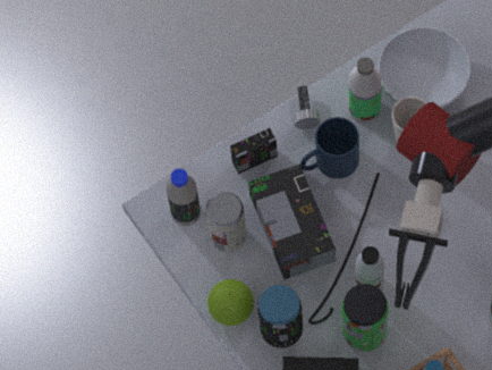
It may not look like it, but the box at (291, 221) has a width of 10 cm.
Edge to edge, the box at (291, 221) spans 10 cm.
